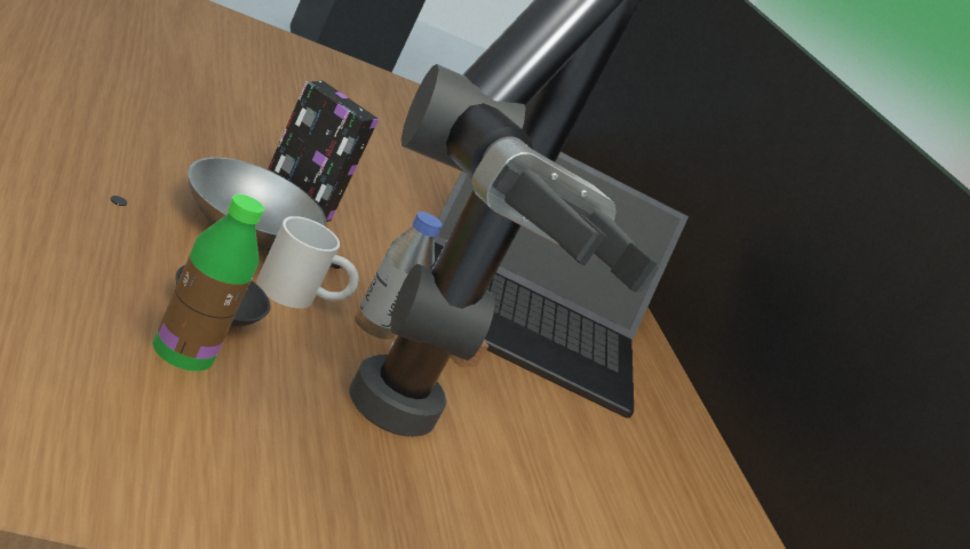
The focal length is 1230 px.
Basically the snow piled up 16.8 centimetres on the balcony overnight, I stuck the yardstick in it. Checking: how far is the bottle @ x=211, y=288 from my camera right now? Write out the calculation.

Actual span ≈ 5.8 cm
Opposite edges: (184, 268), (242, 294)
Apparent span = √((242 − 184)² + (294 − 268)²) = 64 px
Distance = focal length × actual span / apparent span = 1230 × 5.8 / 64 = 111.5 cm
